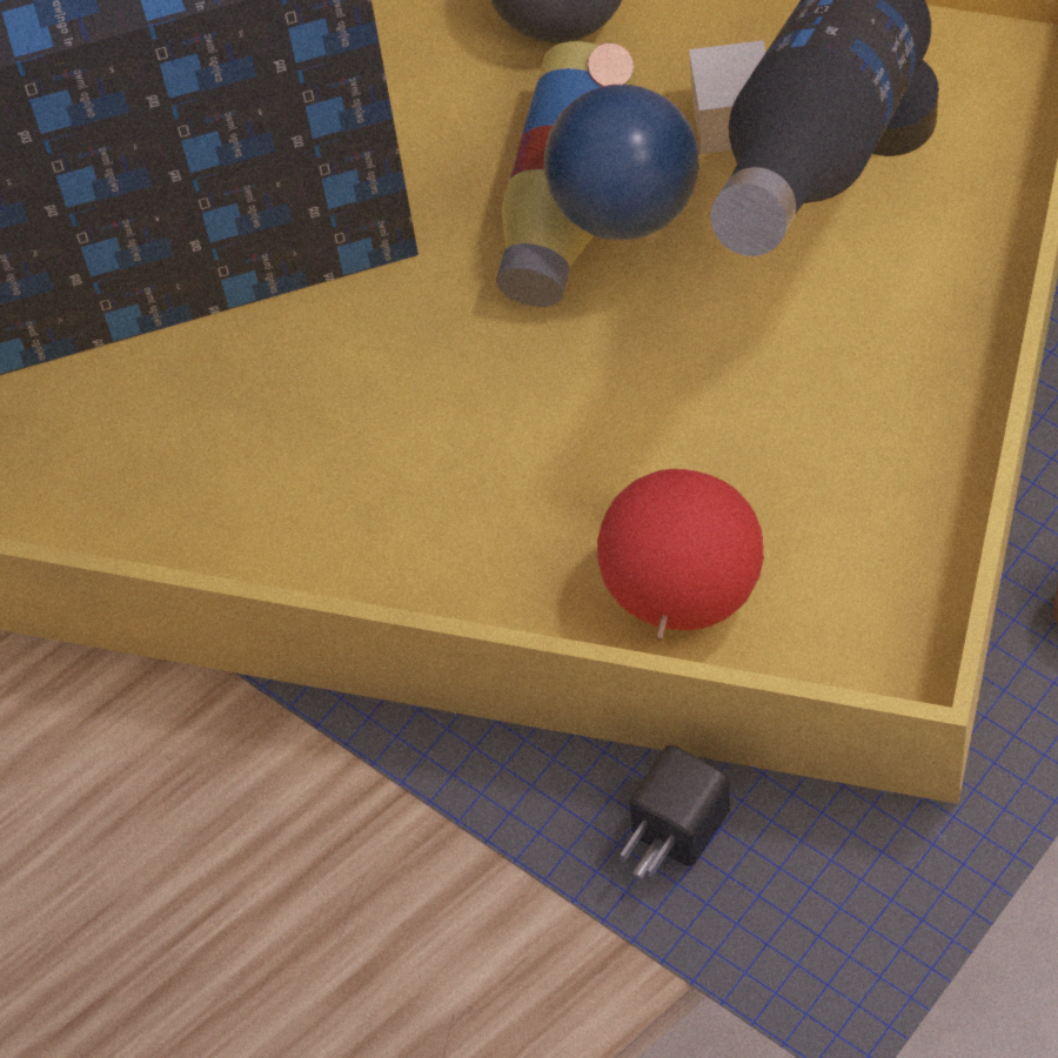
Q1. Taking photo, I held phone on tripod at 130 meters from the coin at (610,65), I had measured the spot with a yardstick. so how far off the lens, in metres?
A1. That 130 meters doesn't fit this picture. I'd estimate 1.46 meters.

